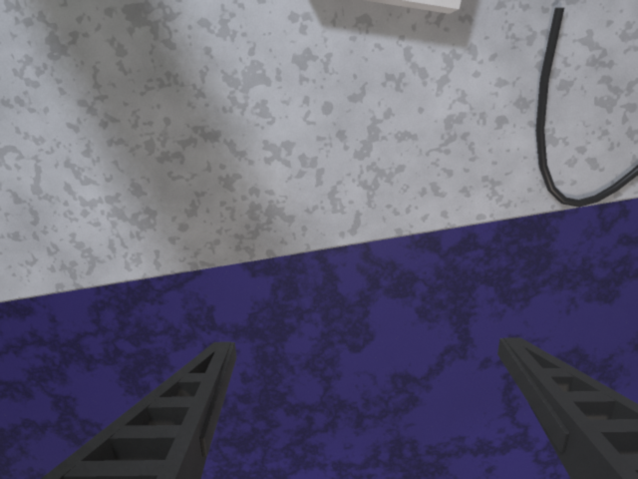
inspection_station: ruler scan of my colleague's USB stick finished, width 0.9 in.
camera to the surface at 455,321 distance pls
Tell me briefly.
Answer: That's 50.4 in.
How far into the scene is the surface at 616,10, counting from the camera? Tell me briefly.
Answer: 12 in.
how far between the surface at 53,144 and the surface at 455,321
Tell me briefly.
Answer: About 46 in.
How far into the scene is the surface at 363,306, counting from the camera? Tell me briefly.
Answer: Somewhere near 49.5 in.
